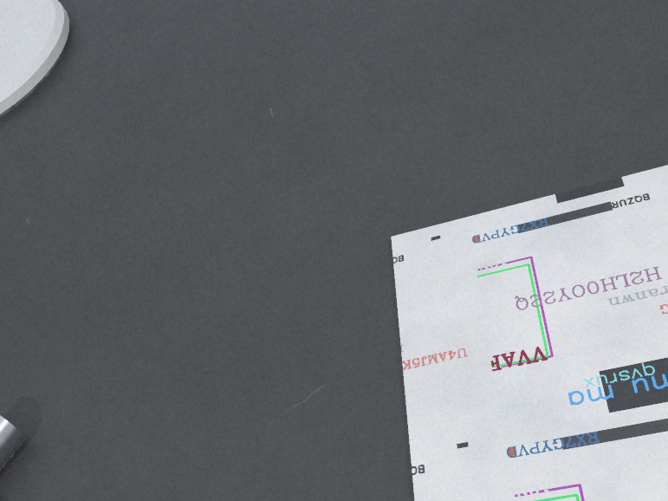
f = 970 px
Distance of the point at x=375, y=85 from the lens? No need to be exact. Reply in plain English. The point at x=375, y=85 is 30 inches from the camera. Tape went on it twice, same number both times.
The camera is 30 inches from the point at x=375, y=85.
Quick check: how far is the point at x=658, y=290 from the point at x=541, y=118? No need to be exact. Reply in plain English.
It comes to 7 inches.
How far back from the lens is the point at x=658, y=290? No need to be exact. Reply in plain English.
The camera is 21 inches from the point at x=658, y=290.
